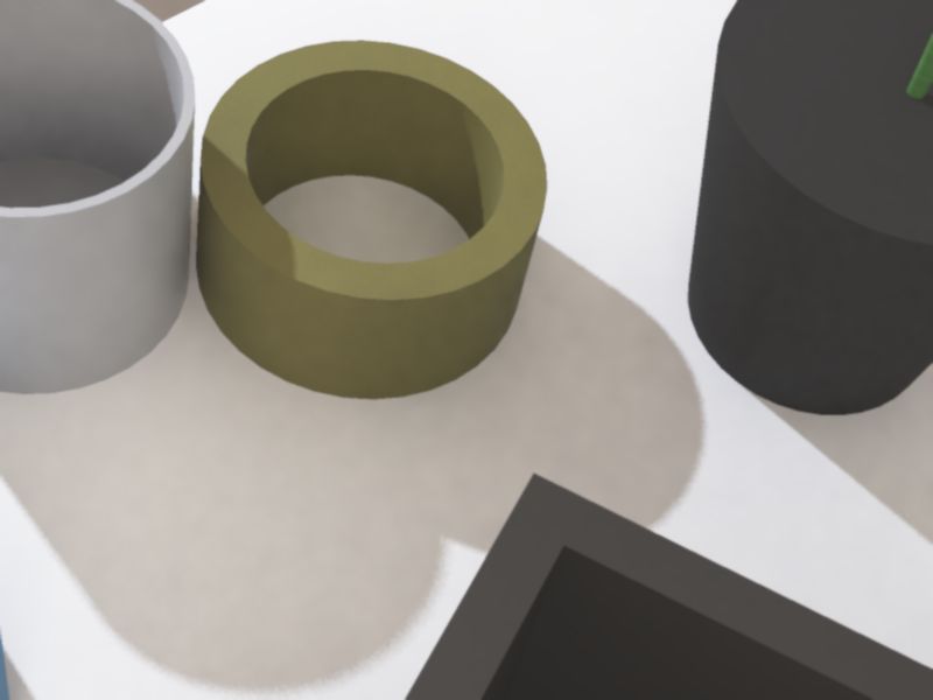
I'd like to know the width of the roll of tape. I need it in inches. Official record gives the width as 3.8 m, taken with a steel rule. 3.8 m can't be right. It looks like about 3.8 in.
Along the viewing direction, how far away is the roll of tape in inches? Maybe 22.5 in.
